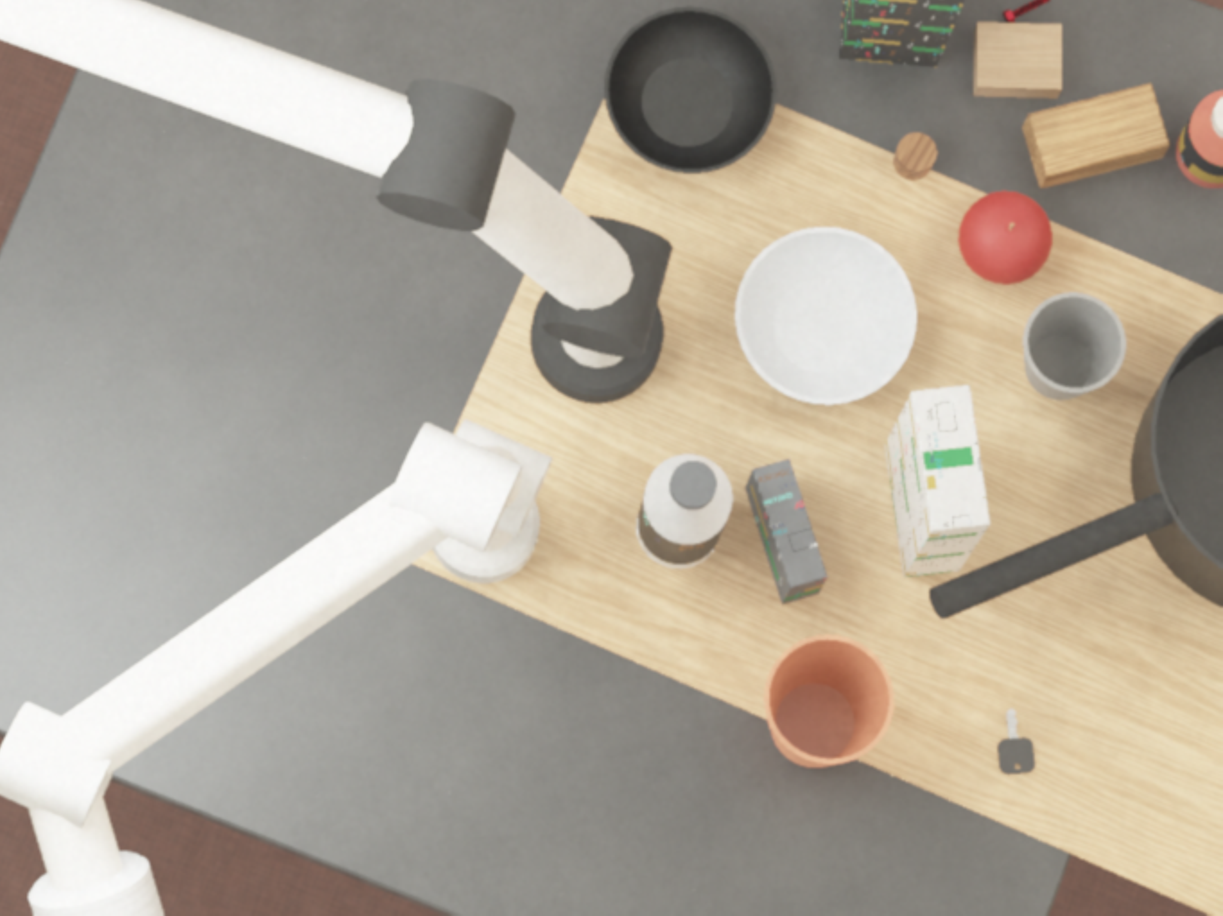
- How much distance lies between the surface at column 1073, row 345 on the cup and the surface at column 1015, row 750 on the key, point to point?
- about 27 cm
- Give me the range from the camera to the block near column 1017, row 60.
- about 379 cm
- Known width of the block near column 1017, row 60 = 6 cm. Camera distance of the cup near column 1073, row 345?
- about 391 cm
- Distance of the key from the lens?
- about 385 cm
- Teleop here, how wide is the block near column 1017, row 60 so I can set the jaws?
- 6 cm
